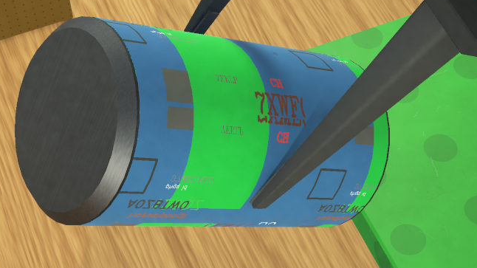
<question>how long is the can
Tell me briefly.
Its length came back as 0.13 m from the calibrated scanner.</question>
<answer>It's 0.13 m long.</answer>
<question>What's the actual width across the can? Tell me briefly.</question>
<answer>0.062 m</answer>
